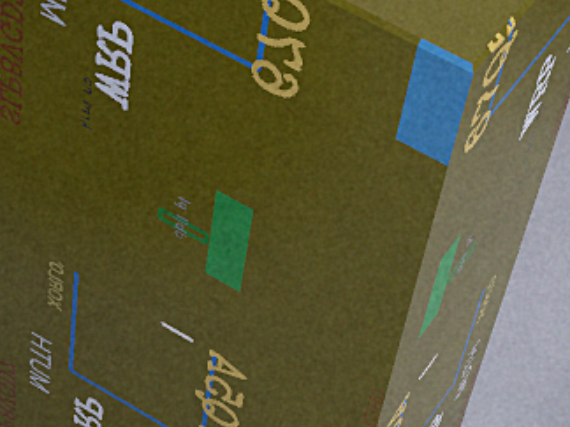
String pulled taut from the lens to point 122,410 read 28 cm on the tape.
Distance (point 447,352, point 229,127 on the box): 6.4 cm.
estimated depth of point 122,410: 28 cm.
